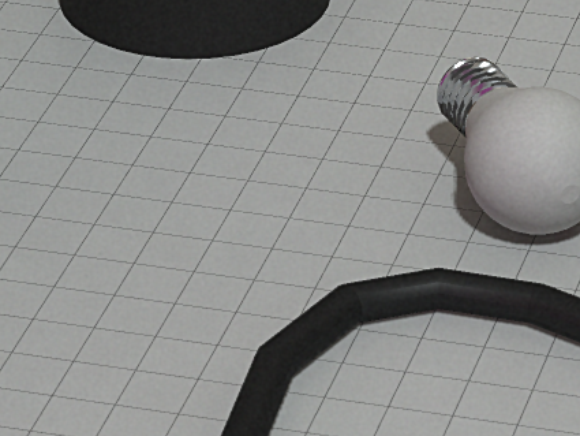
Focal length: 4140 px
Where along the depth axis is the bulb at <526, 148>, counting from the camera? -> Roughly 64.1 cm
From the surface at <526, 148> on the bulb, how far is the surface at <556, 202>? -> Roughly 1 cm
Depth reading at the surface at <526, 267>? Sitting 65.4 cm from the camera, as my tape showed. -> 65.4 cm
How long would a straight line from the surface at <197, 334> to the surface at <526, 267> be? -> Roughly 5.5 cm
